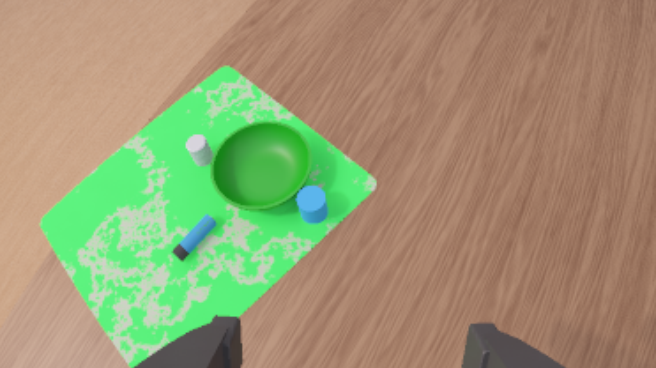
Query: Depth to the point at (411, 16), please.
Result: 58.4 cm
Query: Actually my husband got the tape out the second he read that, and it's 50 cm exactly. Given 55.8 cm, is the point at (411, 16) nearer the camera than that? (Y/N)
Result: Y
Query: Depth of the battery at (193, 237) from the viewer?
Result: 37.6 cm
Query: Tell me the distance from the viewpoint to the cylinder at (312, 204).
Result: 36.9 cm
